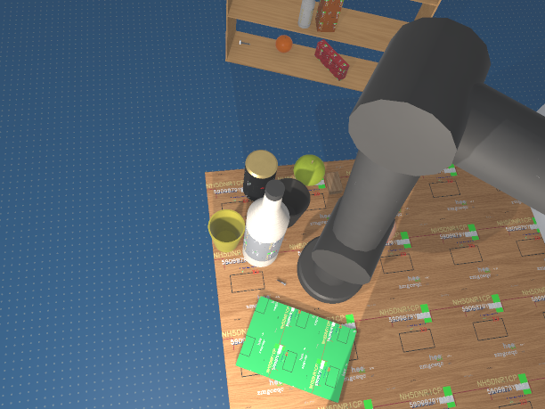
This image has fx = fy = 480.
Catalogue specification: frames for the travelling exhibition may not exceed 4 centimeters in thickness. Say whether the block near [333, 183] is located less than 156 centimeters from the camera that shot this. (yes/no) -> yes
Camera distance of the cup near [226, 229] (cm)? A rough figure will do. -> about 101 centimeters
